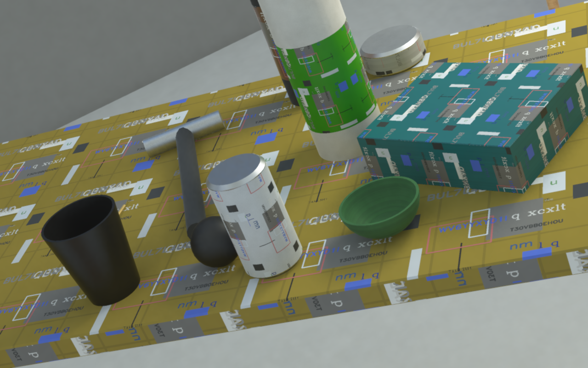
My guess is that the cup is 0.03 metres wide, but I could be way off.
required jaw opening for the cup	0.08 metres.
